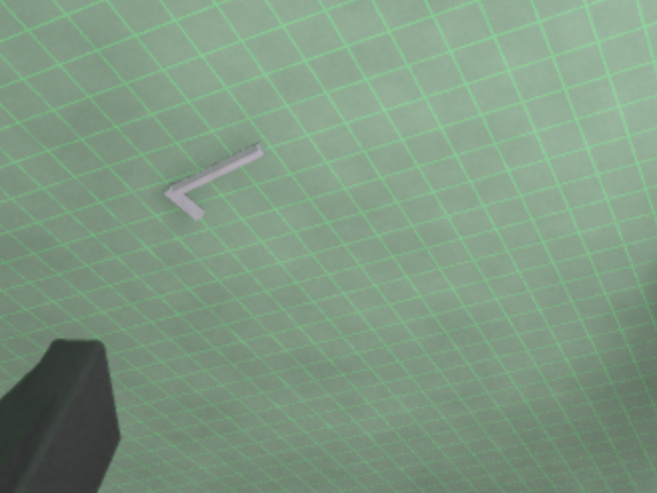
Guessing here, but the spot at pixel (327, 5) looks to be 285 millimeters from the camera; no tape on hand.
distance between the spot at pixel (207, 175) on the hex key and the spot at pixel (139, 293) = 92 millimeters
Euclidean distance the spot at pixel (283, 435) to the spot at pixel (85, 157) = 223 millimeters
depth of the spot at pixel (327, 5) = 253 millimeters
